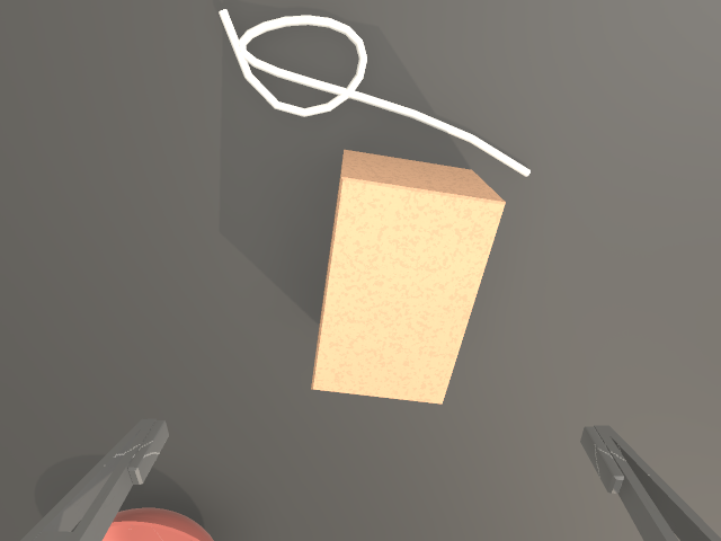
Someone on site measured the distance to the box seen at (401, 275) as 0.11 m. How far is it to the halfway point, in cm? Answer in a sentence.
Going by the figure you gave, it's 5.5 cm.

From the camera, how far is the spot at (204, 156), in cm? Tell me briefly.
Depth: 13 cm.

